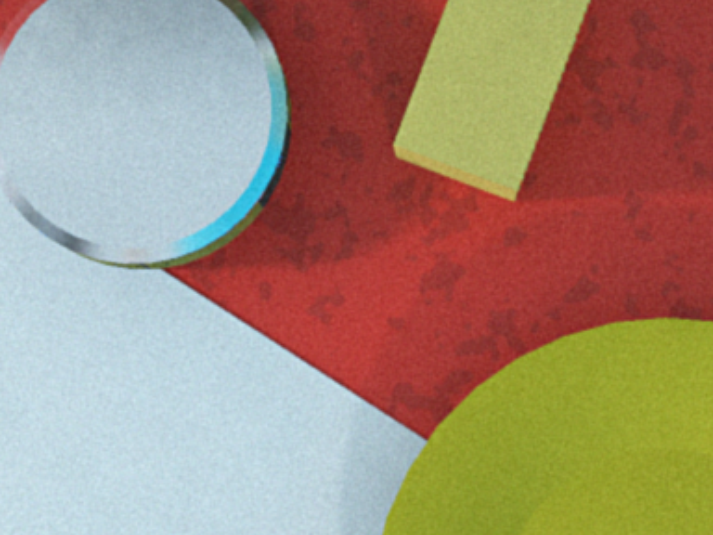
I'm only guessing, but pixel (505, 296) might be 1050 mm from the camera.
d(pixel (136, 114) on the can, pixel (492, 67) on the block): 99 mm
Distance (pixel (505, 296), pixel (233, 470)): 93 mm
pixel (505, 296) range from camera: 898 mm
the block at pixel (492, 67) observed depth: 867 mm
